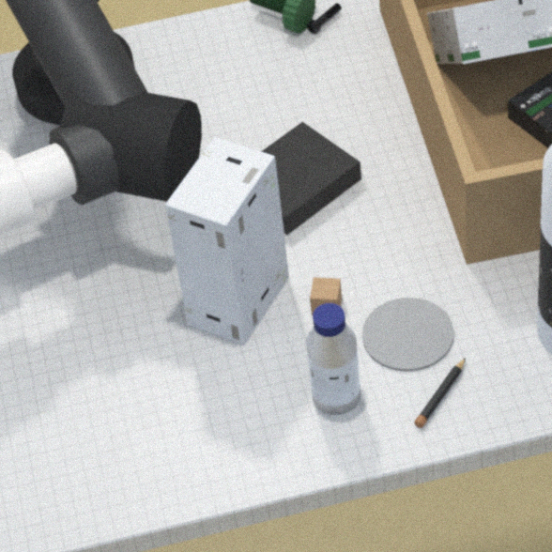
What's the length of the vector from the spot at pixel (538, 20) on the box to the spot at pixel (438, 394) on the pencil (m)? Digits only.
0.42
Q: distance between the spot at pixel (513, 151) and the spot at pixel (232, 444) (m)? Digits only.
0.47
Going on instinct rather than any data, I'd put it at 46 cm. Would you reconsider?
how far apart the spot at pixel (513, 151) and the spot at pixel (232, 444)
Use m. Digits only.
0.47
